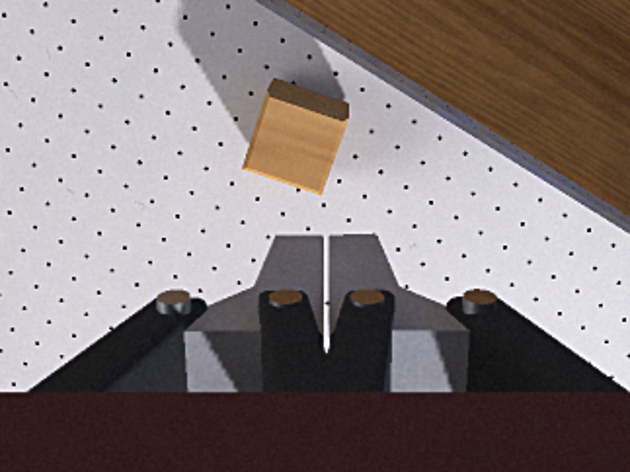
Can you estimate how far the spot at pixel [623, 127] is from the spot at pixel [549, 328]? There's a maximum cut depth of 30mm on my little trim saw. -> 1022mm.
